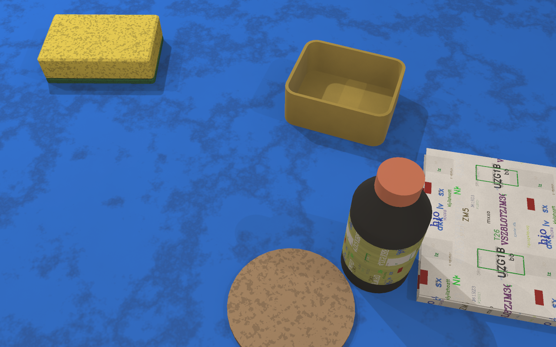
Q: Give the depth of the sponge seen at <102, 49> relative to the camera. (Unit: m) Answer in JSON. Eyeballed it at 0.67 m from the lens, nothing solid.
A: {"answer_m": 0.543}
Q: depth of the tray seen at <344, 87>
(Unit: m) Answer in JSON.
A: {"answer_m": 0.554}
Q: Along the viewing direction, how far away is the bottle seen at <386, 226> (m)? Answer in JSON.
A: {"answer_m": 0.358}
